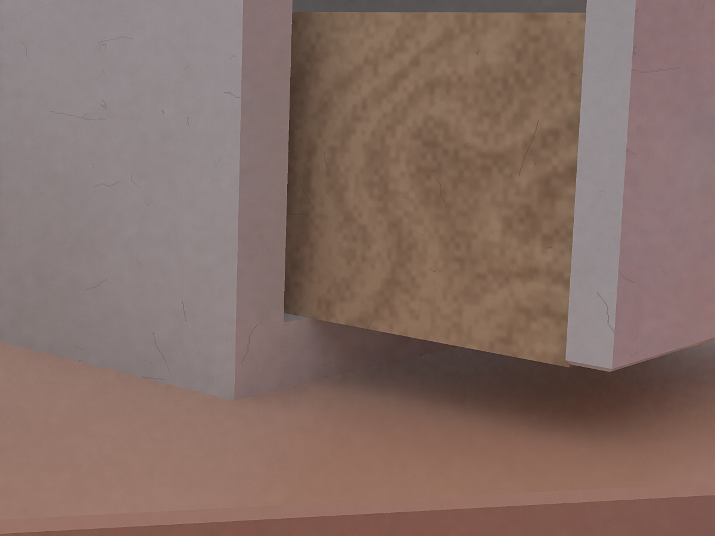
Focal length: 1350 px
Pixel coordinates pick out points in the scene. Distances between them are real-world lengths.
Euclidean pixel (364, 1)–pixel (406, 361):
251 mm
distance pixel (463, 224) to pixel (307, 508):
93 mm
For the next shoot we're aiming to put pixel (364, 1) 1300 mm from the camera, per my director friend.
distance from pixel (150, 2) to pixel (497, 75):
94 mm
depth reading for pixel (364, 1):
598 mm
